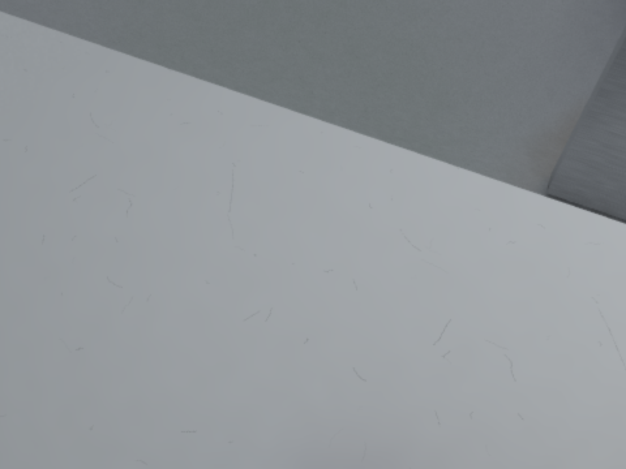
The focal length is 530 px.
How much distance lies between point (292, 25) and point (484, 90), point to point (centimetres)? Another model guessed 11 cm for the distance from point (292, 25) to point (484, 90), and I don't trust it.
73.5 cm
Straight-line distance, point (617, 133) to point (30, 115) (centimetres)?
122 cm
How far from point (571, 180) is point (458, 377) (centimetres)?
121.2 cm
